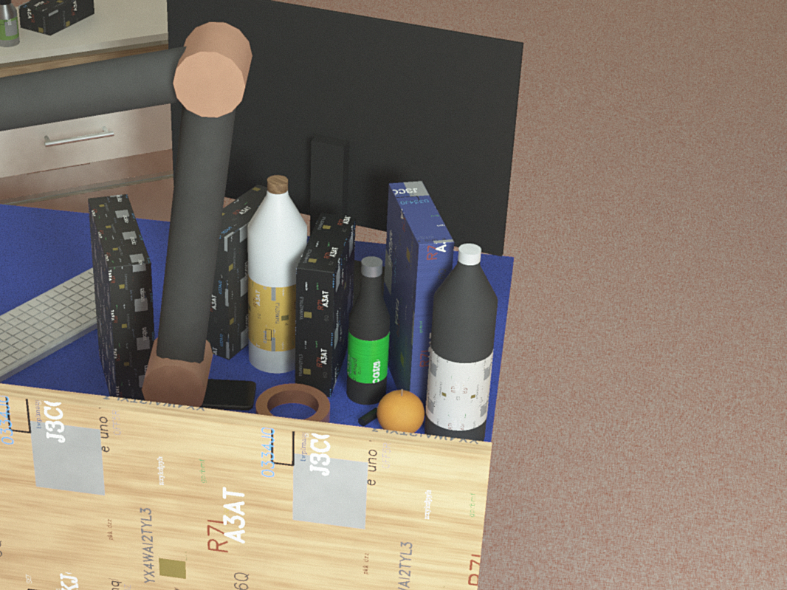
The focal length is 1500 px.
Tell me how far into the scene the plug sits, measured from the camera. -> The camera is separated from the plug by 2.19 m.
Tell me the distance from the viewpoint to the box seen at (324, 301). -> The z-distance from the camera to the box seen at (324, 301) is 2.16 m.
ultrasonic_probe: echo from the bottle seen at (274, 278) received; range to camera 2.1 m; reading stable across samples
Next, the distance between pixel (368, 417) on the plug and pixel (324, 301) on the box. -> Measured point to point, pixel (368, 417) on the plug and pixel (324, 301) on the box are 0.17 m apart.
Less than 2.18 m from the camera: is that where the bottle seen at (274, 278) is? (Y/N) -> Y
